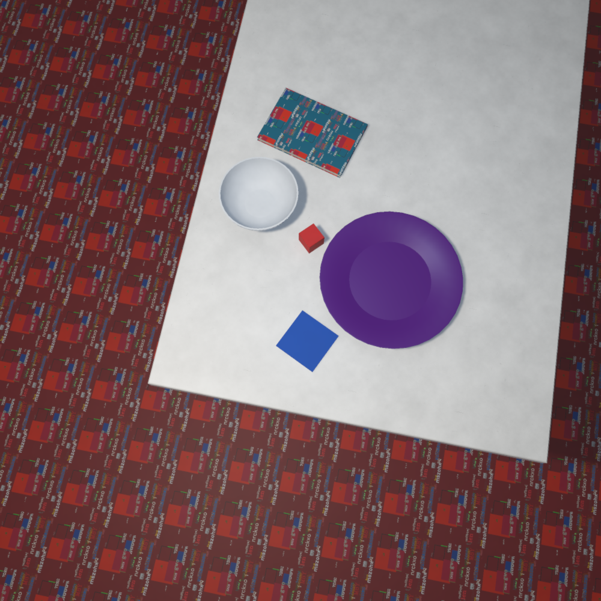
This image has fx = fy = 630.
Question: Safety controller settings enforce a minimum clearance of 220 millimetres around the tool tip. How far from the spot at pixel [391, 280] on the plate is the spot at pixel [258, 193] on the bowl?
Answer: 311 millimetres

